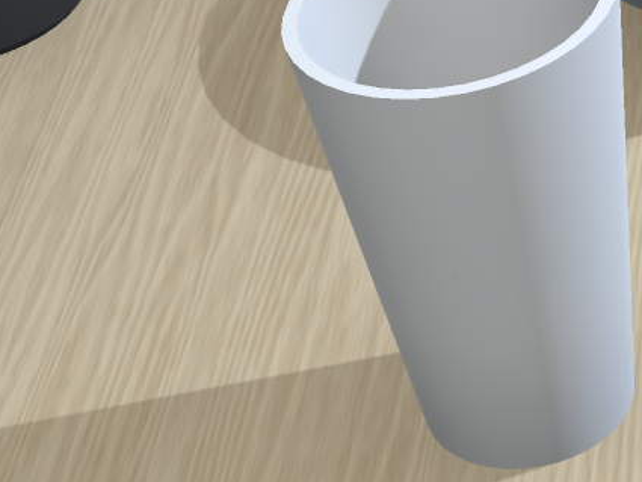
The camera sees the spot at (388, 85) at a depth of 50 centimeters.
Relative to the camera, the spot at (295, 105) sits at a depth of 63 centimeters.
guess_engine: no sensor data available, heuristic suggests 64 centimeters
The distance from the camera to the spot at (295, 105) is 63 centimeters.
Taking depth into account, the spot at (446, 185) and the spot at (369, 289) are 11 centimeters apart.
